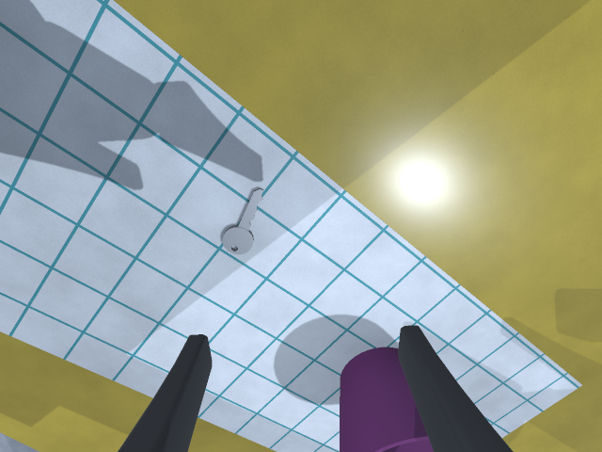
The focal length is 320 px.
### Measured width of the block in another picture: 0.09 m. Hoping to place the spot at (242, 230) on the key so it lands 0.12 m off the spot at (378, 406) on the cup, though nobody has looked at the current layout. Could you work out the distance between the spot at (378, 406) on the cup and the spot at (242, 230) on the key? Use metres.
Straight-line distance, the spot at (378, 406) on the cup to the spot at (242, 230) on the key: 0.14 m.

